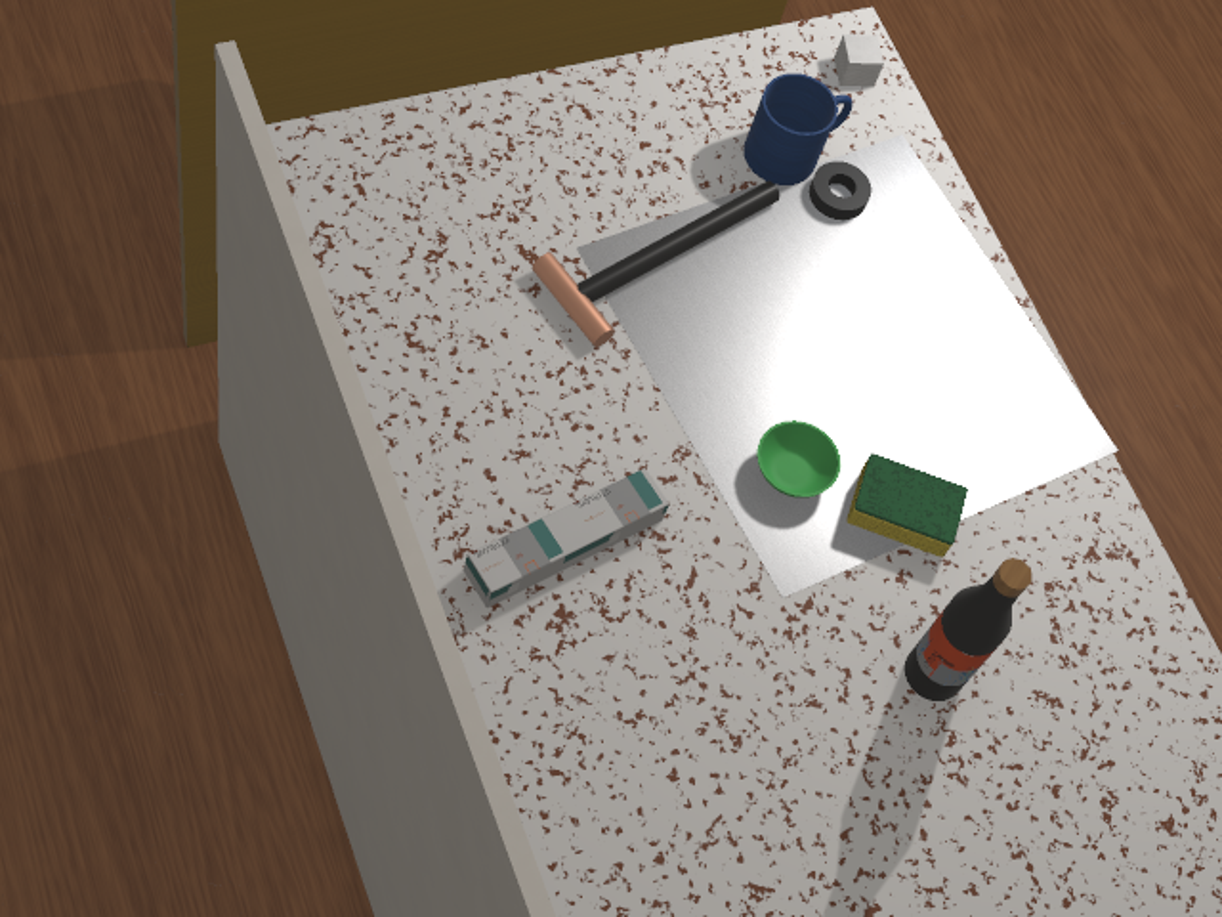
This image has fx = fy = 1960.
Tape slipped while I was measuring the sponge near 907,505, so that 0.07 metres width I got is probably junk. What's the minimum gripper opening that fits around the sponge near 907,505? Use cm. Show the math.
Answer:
Distance from the camera ≈ 197.6 cm
Edge pixels: (895, 540), (920, 470)
Span in pixels = sqrt((920 - 895)^2 + (540 - 470)^2) = 74 px
Physical span = distance from the camera * span in pixels / focal length = 197.6 * 74 / 1960 = 7.5 cm
